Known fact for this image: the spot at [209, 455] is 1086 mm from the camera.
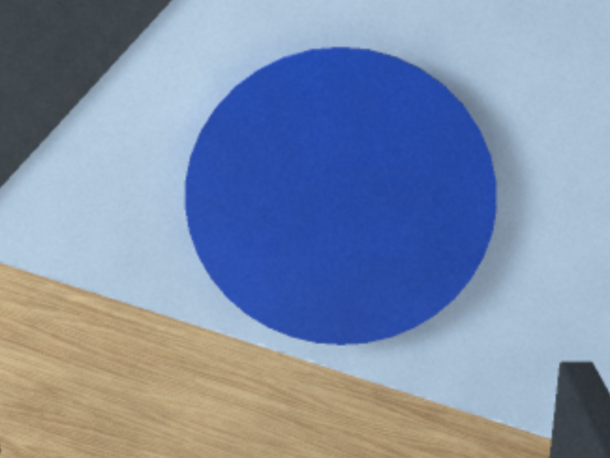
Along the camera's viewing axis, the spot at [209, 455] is 1086 mm out.
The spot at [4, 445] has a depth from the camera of 1099 mm.
